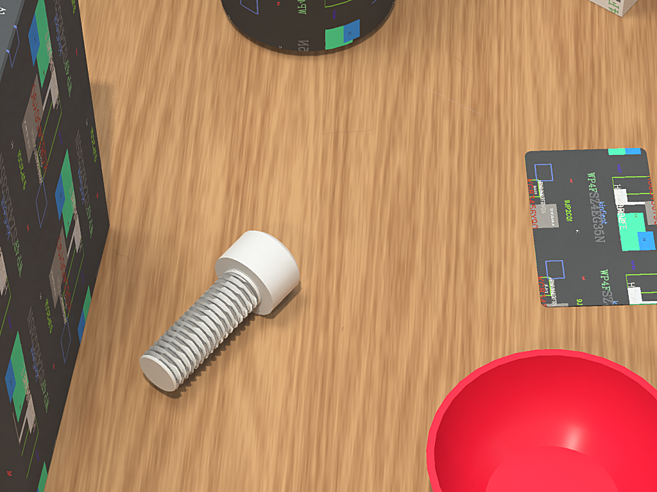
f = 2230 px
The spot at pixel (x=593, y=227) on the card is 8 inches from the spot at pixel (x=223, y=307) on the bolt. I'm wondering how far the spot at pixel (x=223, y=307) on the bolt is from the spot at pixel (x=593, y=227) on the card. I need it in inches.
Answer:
It comes to 8 inches.
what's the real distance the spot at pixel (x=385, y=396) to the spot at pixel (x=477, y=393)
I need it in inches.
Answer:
Straight line: 2 inches.
